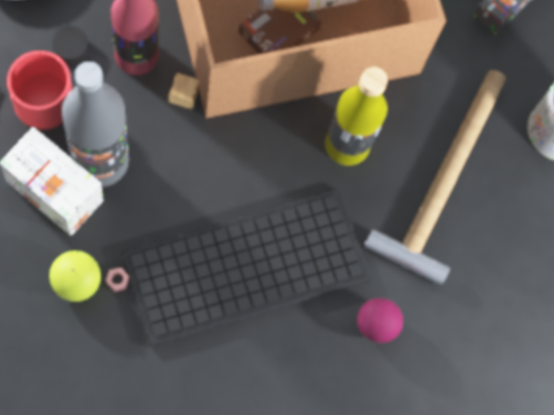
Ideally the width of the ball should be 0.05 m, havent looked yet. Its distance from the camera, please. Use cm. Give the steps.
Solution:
Real span ≈ 5.4 cm
Opposite edges: (364, 304), (395, 335)
Span in pixels = √((395 - 364)² + (335 - 304)²) = 44 px
Focal length ≈ 1300 px
Depth = focal length × real span / span in pixels = 1300 × 5.4 / 44 = 159.5 cm
